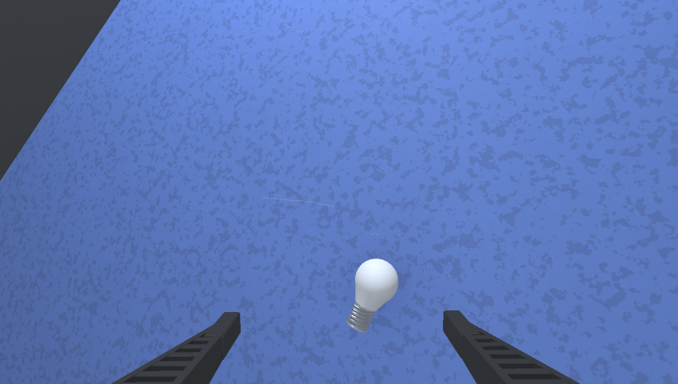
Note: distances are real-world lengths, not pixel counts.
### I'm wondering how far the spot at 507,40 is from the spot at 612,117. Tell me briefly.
Somewhere around 8.1 centimeters.

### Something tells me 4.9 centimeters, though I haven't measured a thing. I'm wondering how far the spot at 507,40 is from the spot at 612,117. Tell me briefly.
They're about 8.1 centimeters apart.

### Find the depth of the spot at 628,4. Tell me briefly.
It's about 20 centimeters away.

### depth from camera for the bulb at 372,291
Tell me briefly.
I'd say 18.6 centimeters.

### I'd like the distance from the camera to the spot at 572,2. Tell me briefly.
Its depth is about 21.1 centimeters.

